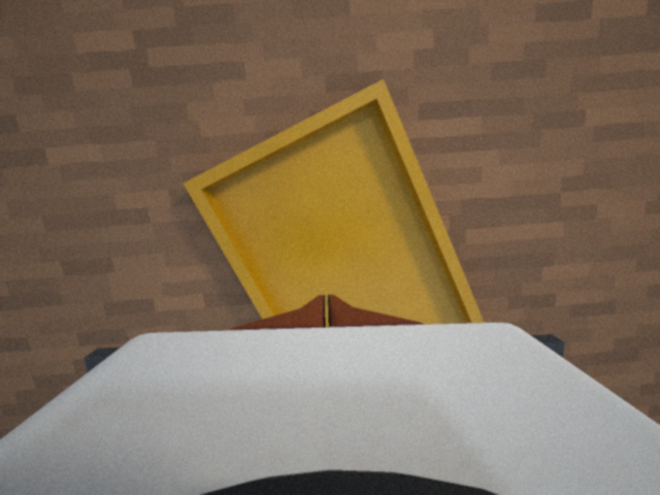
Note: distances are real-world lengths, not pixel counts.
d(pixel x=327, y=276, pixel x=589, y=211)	162 millimetres
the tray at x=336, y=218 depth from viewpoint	175 millimetres
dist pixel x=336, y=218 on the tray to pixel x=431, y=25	112 millimetres
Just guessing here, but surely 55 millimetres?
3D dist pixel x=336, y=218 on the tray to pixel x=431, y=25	112 millimetres
